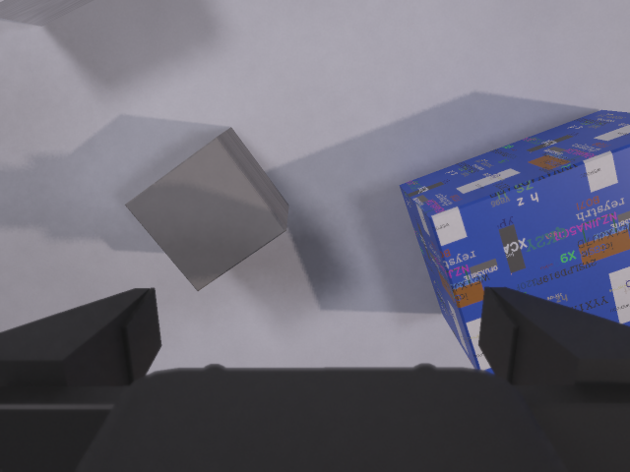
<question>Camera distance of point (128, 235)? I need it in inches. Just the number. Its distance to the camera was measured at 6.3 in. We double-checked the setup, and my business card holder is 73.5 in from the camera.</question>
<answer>6.3</answer>
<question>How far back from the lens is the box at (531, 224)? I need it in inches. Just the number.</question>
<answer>4.8</answer>
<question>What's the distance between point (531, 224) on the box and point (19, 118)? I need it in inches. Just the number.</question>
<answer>5.6</answer>
